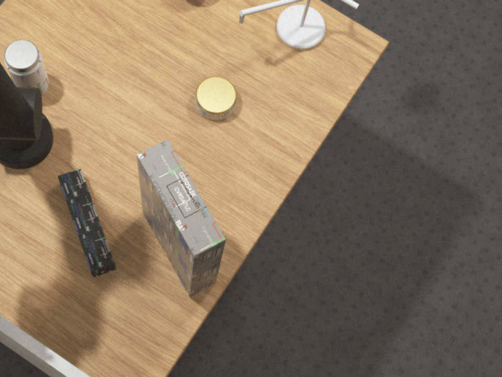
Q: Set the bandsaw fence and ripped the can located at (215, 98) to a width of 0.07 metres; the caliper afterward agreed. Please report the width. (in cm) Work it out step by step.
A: Real size = 7.0 cm, as given
There's nothing to calculate: the width is 7.0 cm.
